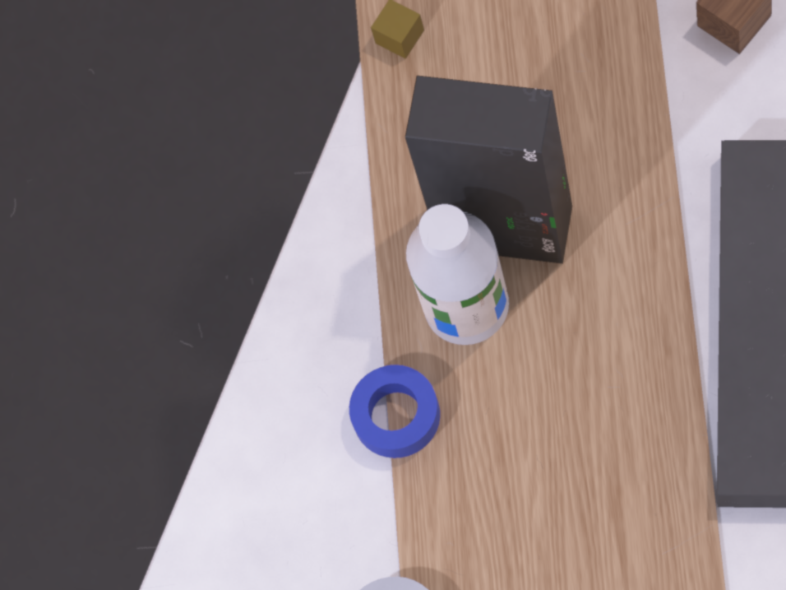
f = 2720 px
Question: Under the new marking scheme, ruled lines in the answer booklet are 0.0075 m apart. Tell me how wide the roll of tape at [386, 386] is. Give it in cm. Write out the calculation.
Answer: Depth ≈ 174.4 cm
Endpoints: (354, 427), (435, 395)
Span in the image = √((435 − 354)² + (427 − 395)²) = 87 px
Actual span = depth × span in the image / focal length = 174.4 × 87 / 2720 = 5.6 cm
